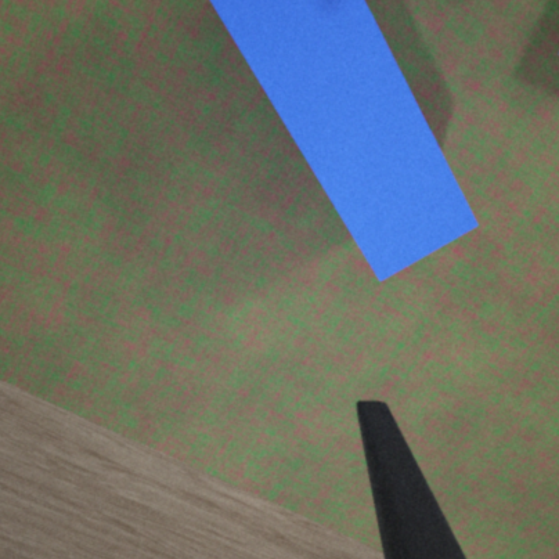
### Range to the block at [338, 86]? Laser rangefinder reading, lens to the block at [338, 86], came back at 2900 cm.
About 19.2 cm, going by the photo. Is 2900 cm a typo?

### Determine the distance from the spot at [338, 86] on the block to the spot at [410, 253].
Approximately 8.2 cm

